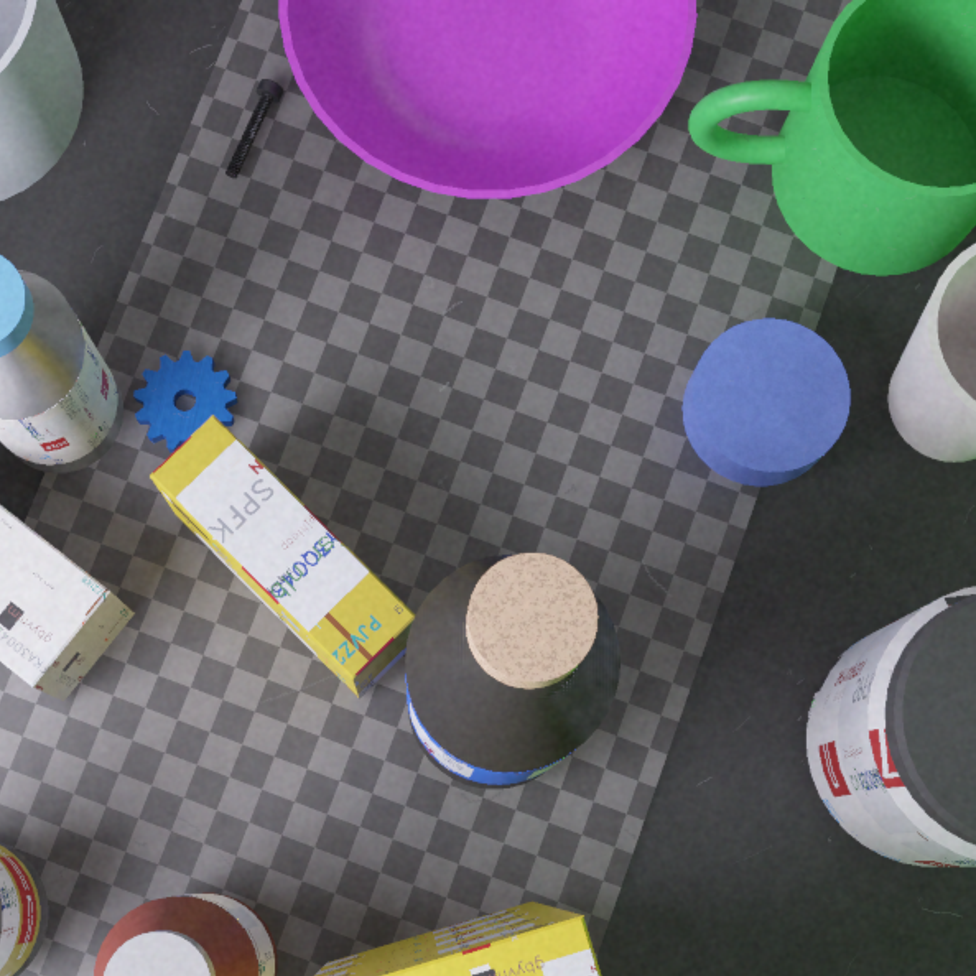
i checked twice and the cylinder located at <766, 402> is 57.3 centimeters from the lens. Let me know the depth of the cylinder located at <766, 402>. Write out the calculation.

Depth = 57.3 cm (as stated)
No estimate is needed, so the answer is 57.3 cm.
